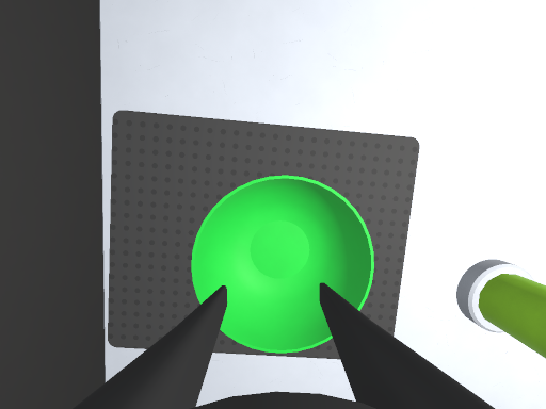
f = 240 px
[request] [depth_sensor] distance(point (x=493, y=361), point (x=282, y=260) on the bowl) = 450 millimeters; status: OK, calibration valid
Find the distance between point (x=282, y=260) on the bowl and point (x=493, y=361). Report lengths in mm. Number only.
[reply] 450
